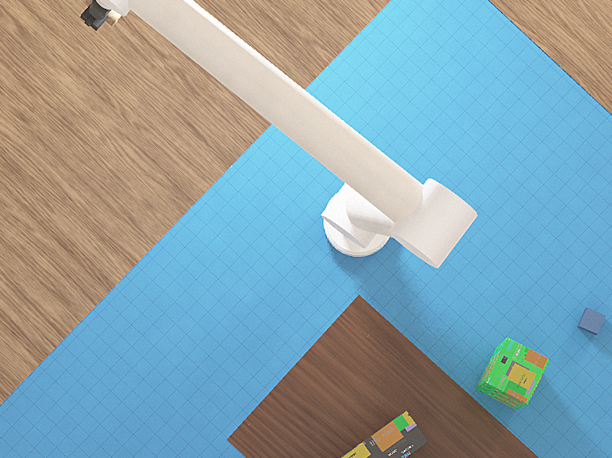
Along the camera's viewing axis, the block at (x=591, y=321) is 4.16 meters out.
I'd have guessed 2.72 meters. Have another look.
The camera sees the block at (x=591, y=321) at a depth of 4.16 meters.
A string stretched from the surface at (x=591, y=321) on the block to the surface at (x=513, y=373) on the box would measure 0.24 meters.
